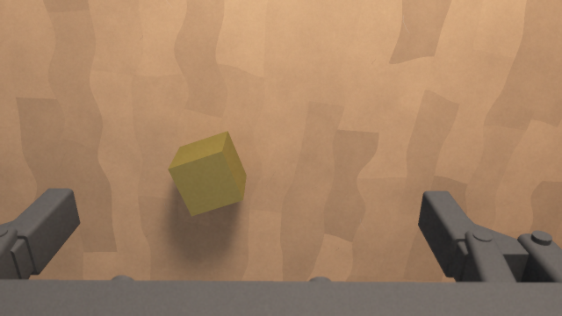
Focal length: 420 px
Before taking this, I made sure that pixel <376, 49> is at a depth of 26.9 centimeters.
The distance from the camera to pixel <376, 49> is 26.9 centimeters.
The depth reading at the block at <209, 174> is 26.2 centimeters.
